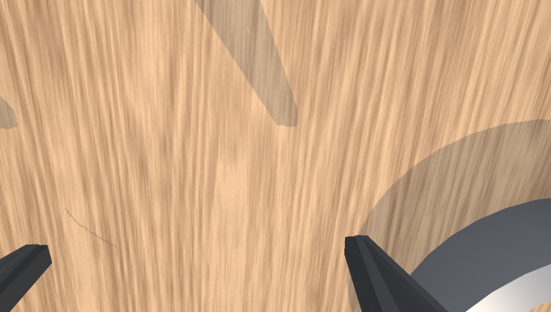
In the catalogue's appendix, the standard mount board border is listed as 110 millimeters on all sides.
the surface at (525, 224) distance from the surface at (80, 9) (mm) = 125
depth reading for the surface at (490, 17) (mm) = 93
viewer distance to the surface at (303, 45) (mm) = 96
